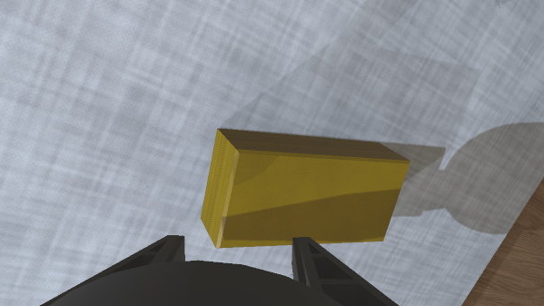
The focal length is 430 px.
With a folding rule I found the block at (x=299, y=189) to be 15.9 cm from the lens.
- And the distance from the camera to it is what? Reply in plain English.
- Based on your figure, 15.9 cm.
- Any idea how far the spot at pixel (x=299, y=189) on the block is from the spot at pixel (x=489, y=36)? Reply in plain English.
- 12.2 cm
